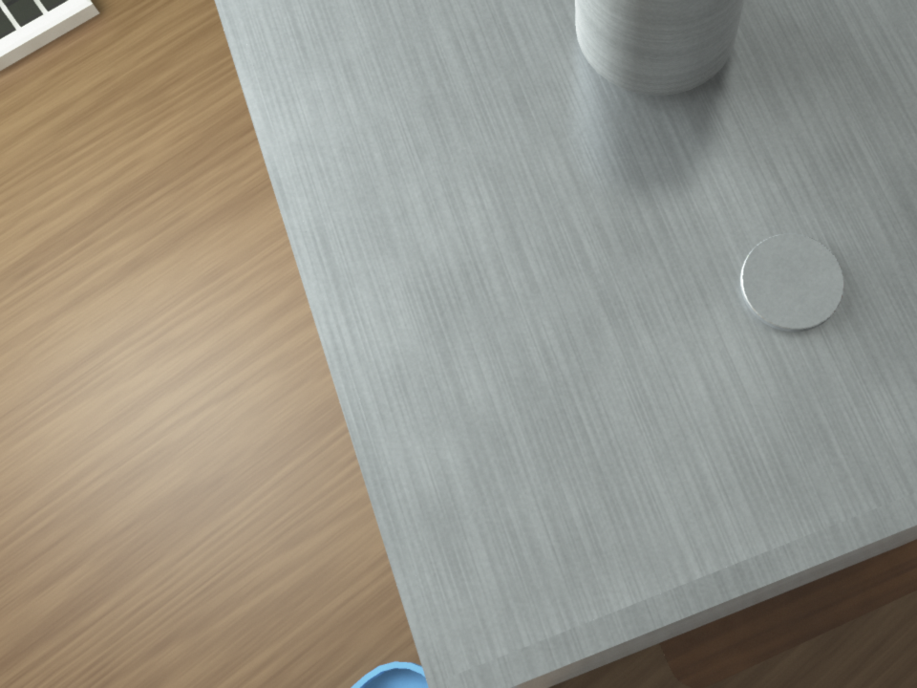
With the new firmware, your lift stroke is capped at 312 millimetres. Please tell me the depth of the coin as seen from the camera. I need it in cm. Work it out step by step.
Actual size ≈ 2.2 cm
Endpoints: (740, 282), (843, 282)
Size in the image = 843 - 740 = 103 px
Focal length ≈ 1010 px
Distance = focal length × actual size / size in the image = 1010 × 2.2 / 103 = 21.6 cm
